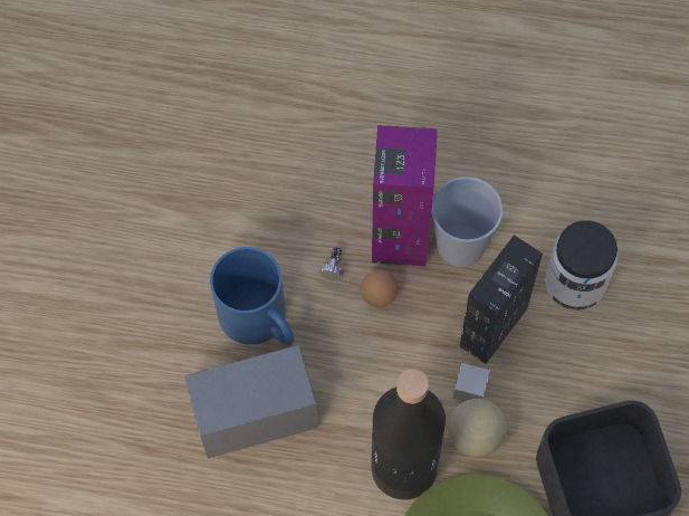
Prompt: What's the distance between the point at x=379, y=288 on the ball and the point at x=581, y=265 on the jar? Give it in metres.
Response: 0.24 meters

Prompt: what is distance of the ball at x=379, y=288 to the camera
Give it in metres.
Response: 1.8 meters

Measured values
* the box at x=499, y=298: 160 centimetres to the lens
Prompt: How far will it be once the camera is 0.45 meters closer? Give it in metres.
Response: 1.15 meters

